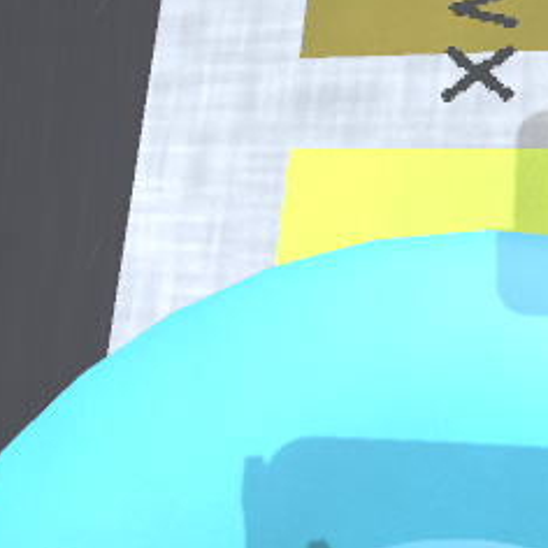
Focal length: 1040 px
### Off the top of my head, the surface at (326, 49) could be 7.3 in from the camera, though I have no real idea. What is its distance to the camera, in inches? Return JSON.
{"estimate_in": 7.4}

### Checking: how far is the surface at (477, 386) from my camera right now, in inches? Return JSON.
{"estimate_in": 6.1}

